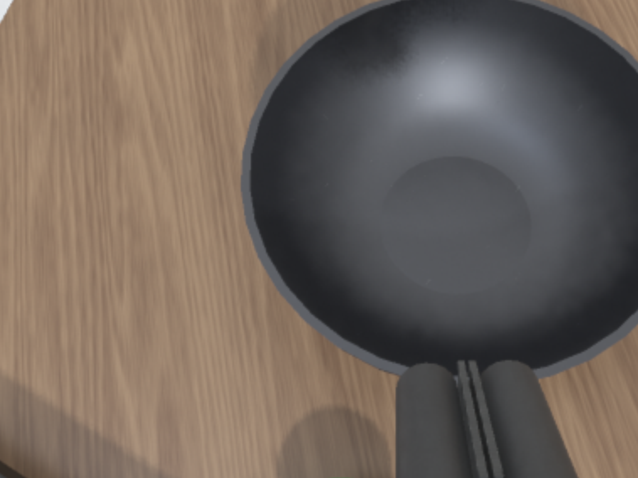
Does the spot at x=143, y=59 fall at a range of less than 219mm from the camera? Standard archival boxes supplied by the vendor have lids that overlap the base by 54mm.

No

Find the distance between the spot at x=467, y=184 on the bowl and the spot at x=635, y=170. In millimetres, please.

65mm

